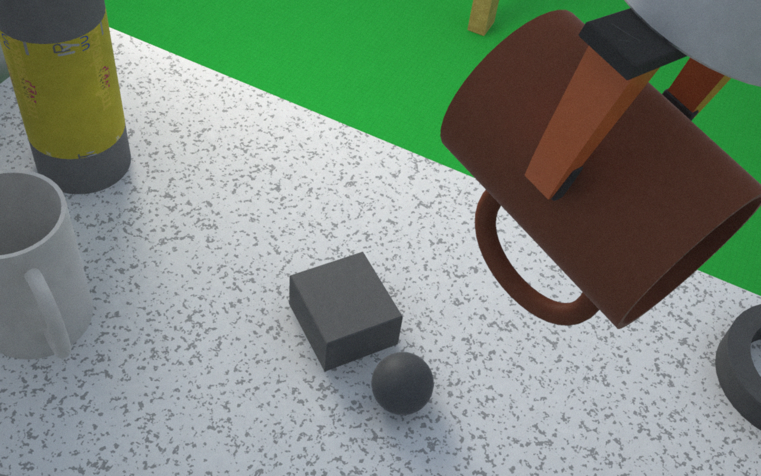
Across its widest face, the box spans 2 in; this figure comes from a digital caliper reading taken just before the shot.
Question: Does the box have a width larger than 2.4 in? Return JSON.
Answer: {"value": false}

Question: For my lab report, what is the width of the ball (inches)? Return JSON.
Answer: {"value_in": 1.2}

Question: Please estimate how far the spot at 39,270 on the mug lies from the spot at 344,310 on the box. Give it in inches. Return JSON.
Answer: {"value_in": 6}

